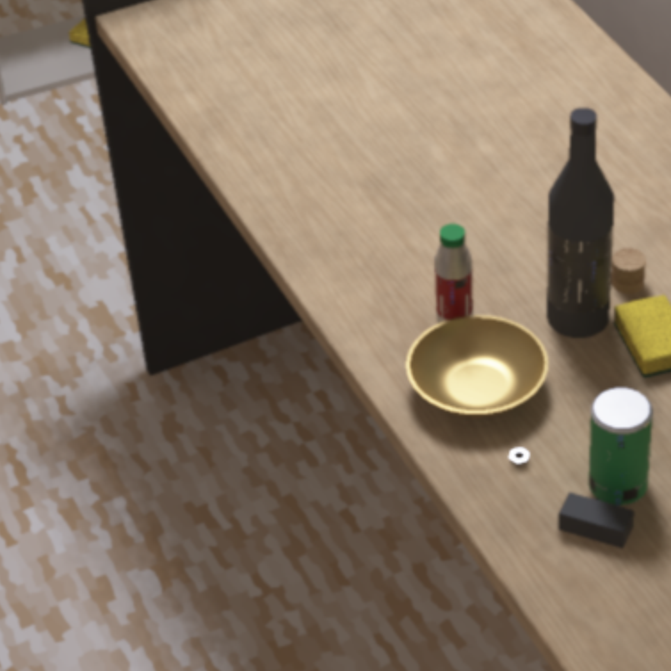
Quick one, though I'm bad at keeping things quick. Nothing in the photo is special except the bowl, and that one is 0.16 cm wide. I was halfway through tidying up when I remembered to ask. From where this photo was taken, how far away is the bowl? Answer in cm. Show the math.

0.16 cm can't be right, so I'll go by the picture.
True size ≈ 16.0 cm
Opposite edges: (408, 365), (547, 365)
Size in pixels = 547 − 408 = 139 px
Focal length ≈ 2040 px
Distance from the camera = focal length × true size / size in pixels = 2040 × 16.0 / 139 = 234.8 cm
